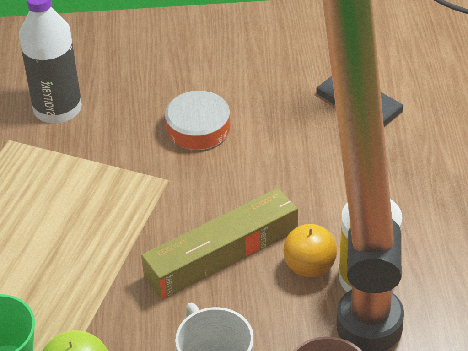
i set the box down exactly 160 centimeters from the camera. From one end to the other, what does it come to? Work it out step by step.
Distance ≈ 160.0 cm (given)
Edges: (146, 279), (295, 205)
Span in pixels = √((295 - 146)² + (279 - 205)²) = 166 px
Focal length ≈ 1310 px
True span = distance × span in pixels / focal length = 160.0 × 166 / 1310 = 20.3 cm
